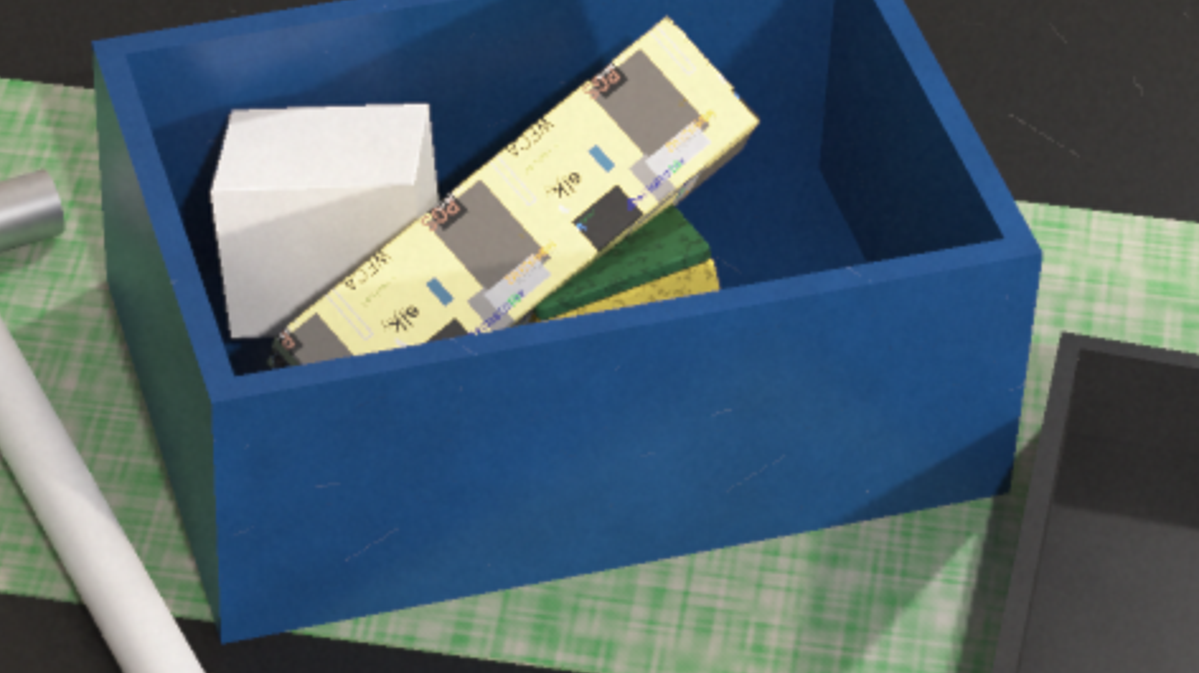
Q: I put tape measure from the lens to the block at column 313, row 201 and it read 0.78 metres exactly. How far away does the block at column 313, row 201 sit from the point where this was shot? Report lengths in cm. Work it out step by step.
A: Distance ≈ 78.0 cm (from the question)
No estimate is needed, so the answer is 78.0 cm.
